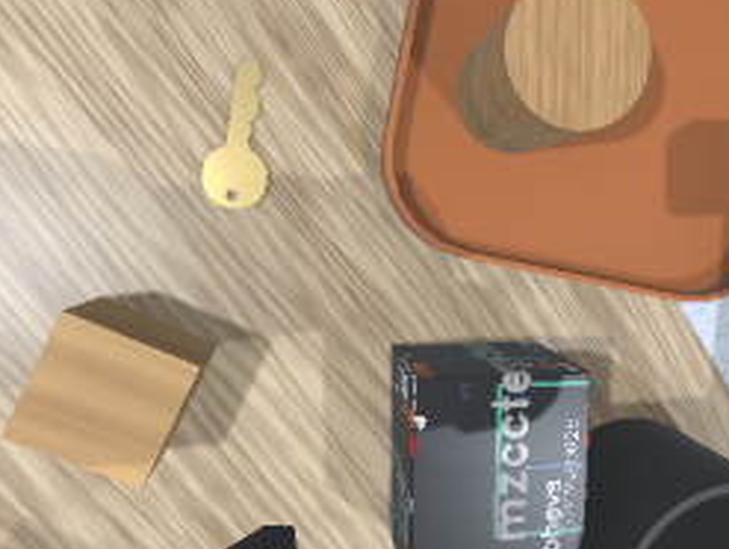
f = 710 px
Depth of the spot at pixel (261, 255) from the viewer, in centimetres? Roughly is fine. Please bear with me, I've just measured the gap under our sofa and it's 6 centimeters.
26

